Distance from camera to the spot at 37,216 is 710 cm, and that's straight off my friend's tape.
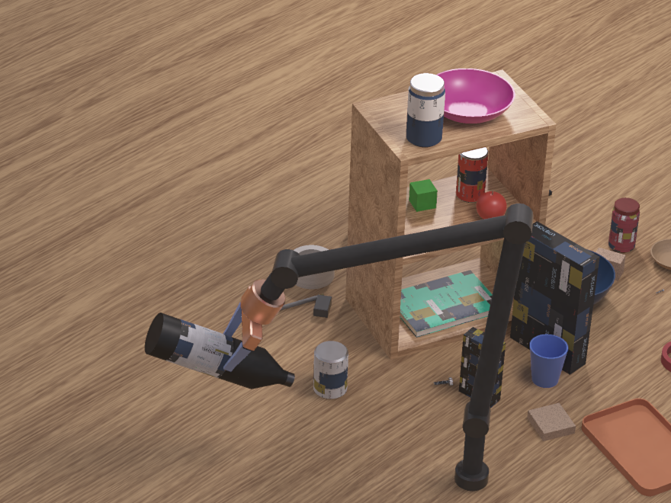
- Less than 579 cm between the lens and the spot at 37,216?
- No
